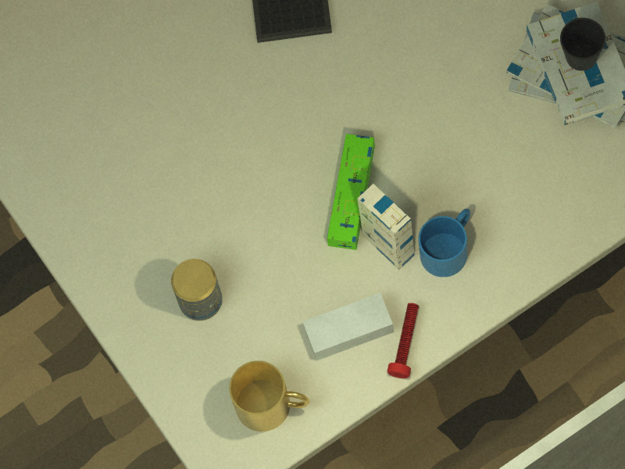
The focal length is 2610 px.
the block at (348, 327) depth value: 4.28 m
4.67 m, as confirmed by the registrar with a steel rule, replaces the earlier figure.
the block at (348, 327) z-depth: 4.67 m
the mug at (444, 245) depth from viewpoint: 4.76 m
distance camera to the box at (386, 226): 4.57 m
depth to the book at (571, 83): 4.8 m
